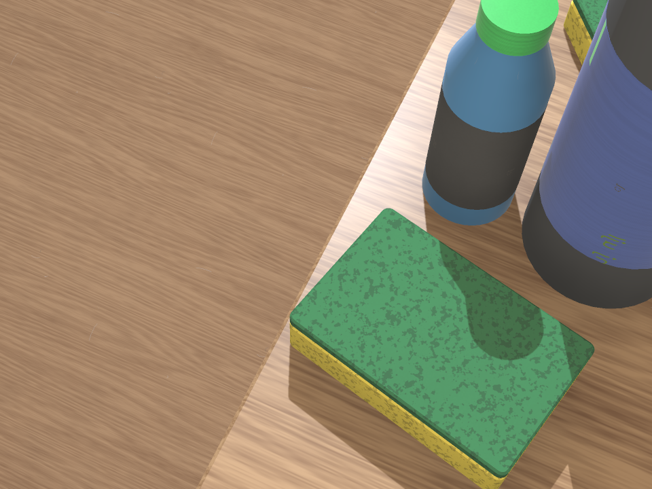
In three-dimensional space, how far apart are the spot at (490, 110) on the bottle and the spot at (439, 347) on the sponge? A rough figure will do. 0.1 metres
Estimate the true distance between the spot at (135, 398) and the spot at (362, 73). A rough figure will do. 0.67 metres
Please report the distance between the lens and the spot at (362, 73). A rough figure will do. 1.69 metres
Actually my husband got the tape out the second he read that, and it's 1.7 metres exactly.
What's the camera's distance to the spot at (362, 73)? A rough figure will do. 1.7 metres
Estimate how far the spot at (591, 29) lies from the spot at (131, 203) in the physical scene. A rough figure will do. 1.13 metres
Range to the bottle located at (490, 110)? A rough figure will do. 0.41 metres
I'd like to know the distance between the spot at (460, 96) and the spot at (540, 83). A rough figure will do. 0.03 metres
